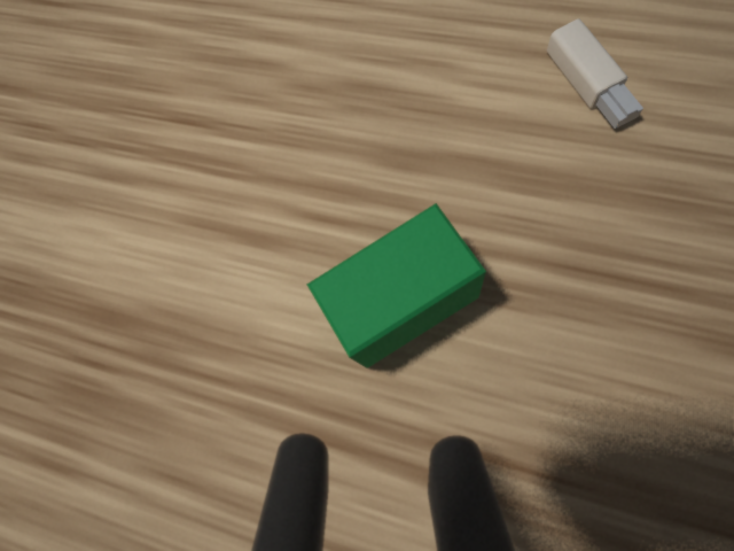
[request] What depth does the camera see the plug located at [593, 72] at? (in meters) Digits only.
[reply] 0.219
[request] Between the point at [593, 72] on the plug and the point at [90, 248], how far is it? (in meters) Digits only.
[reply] 0.254
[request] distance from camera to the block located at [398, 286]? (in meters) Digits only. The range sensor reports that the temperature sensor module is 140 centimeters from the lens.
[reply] 0.176
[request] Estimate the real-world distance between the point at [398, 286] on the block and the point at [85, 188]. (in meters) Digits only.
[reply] 0.188
